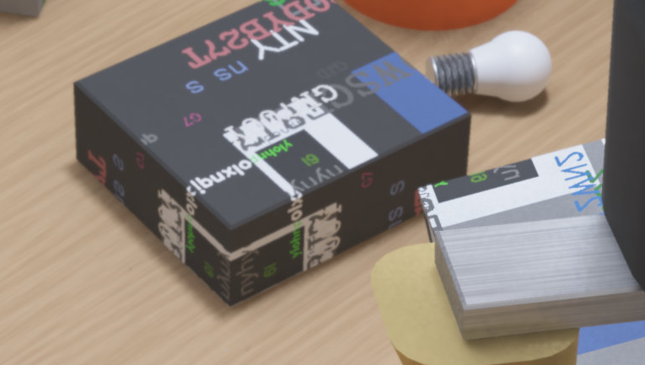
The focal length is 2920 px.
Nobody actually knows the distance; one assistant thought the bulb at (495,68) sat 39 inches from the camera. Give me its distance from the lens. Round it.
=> Roughly 32 inches
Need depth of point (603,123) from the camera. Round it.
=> Roughly 32 inches
